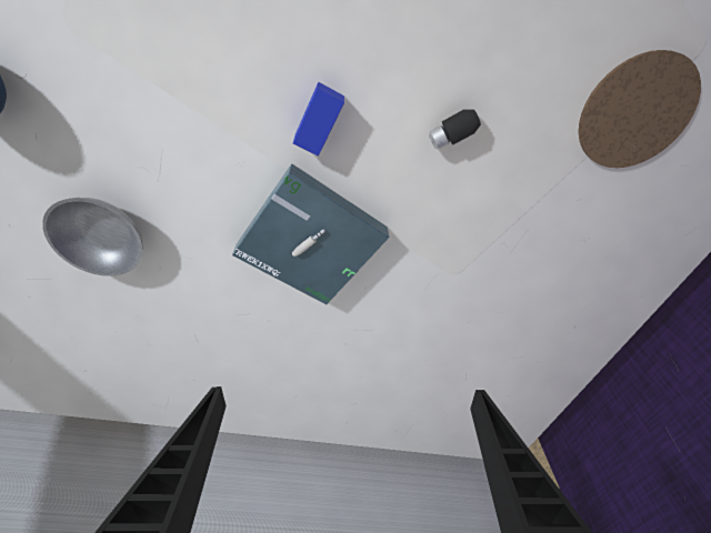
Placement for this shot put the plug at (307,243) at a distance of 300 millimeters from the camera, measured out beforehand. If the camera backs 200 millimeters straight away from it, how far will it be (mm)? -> 500
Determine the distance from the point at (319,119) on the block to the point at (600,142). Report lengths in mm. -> 200
